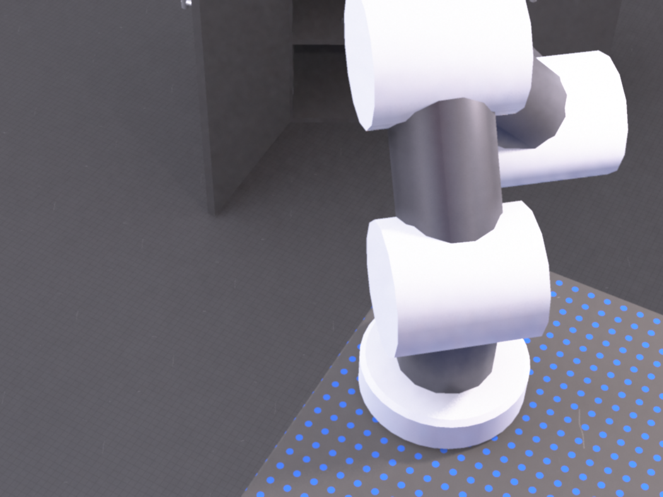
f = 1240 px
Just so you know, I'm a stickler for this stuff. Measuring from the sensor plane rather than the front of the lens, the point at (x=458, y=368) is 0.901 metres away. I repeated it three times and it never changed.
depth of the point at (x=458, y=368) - 0.901 metres
